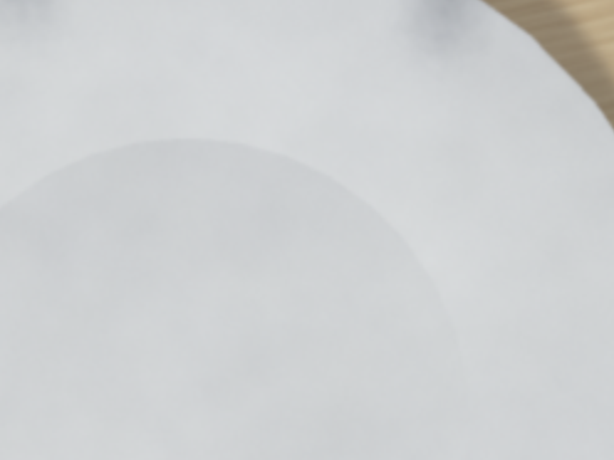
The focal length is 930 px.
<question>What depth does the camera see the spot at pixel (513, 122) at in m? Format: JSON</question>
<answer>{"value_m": 0.221}</answer>
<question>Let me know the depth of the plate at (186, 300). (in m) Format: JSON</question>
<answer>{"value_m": 0.23}</answer>
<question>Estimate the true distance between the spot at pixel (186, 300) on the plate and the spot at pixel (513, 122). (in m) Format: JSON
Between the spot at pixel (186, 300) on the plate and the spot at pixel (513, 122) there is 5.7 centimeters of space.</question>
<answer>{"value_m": 0.057}</answer>
